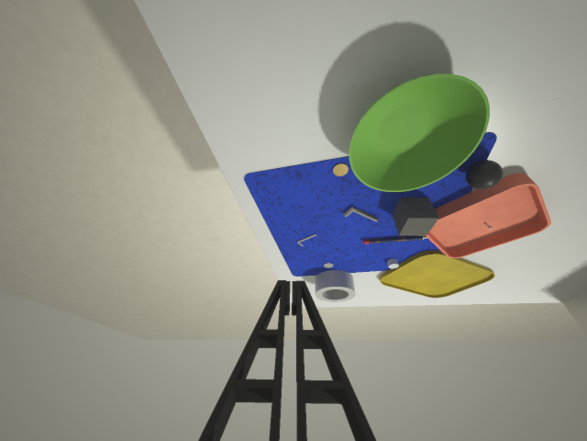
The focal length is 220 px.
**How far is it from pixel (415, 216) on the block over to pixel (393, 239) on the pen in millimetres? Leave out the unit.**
126

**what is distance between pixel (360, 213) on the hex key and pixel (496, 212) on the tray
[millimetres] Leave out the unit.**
253

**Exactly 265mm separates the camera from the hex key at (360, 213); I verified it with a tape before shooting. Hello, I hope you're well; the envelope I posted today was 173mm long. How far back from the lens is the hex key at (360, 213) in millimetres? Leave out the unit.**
265

